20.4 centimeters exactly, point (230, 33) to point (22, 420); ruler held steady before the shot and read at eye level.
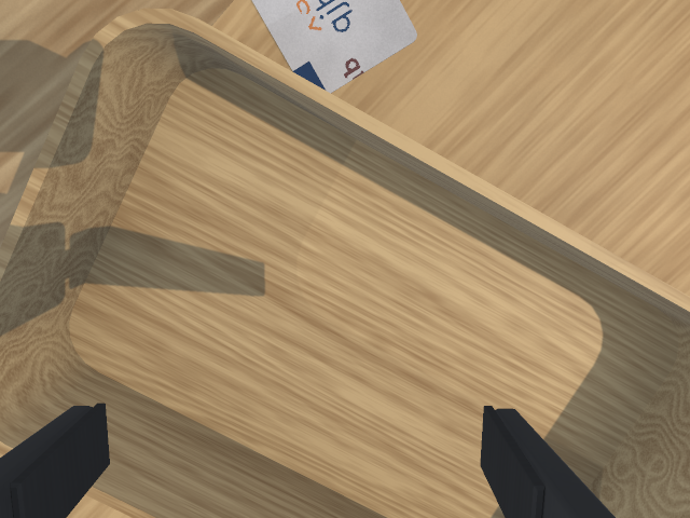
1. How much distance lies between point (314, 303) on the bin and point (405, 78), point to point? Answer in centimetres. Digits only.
12.6
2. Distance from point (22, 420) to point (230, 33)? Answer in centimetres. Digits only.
20.4
